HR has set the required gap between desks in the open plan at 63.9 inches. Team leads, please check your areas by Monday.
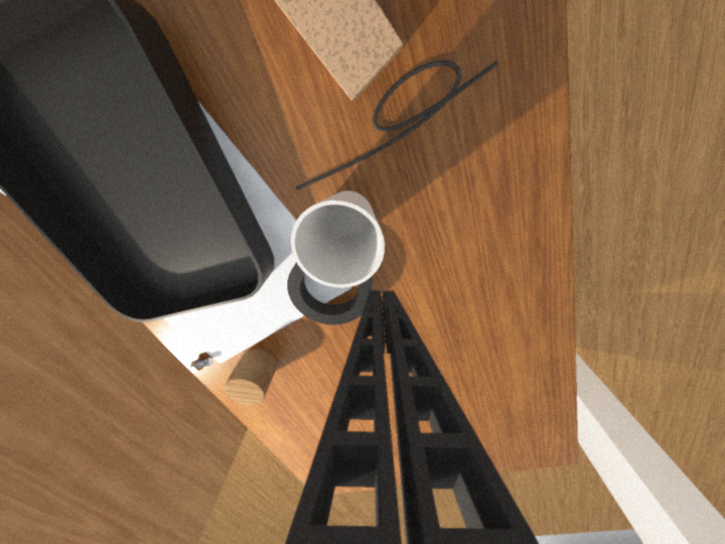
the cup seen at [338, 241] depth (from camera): 11.8 inches
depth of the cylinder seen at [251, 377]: 14.7 inches
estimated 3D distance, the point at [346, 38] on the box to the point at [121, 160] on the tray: 10.7 inches
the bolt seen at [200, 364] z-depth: 16.7 inches
